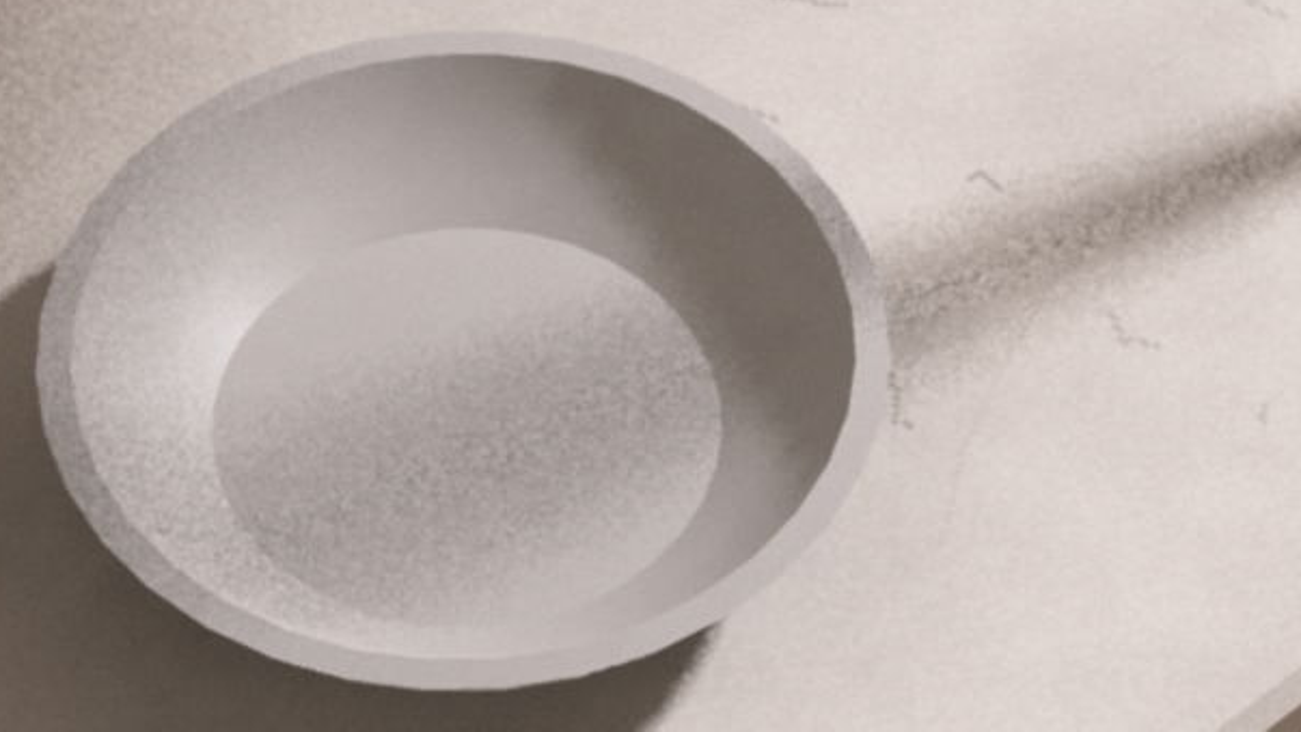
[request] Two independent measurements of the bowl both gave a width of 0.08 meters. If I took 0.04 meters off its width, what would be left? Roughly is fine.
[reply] 0.04 meters.
